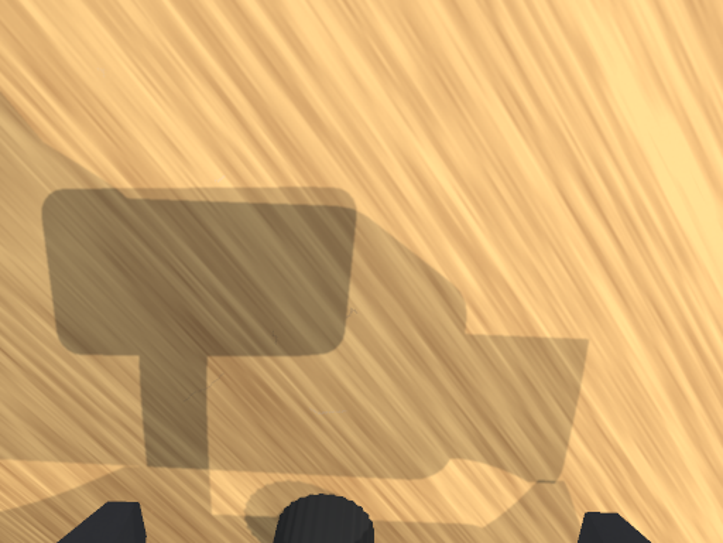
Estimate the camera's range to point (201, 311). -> ~0.113 m.
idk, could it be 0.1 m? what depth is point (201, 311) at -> ~0.113 m.
